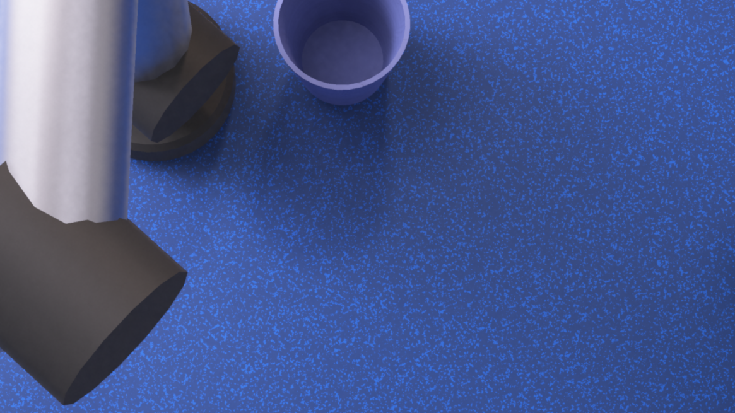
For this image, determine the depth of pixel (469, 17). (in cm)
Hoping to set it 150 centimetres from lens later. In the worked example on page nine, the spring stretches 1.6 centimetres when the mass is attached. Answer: ~164.6 centimetres
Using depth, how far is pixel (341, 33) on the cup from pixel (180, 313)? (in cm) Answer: ~20.6 centimetres
